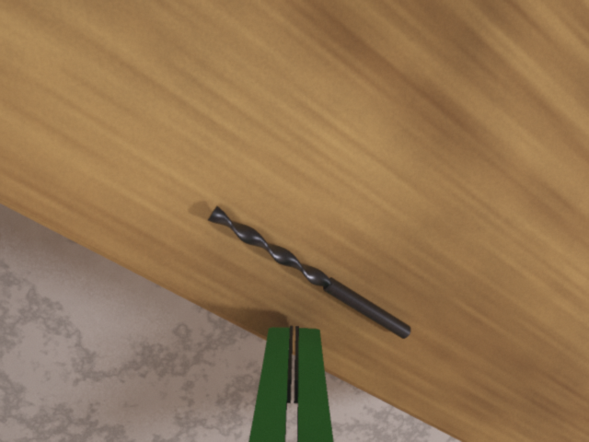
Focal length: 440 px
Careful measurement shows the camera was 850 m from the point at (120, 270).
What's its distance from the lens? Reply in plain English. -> 850 m can't be right. It looks like about 847 mm.
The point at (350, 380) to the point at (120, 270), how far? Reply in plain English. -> roughly 796 mm
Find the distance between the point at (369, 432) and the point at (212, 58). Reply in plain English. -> Around 1120 mm.
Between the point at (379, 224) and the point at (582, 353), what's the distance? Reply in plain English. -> About 89 mm apart.
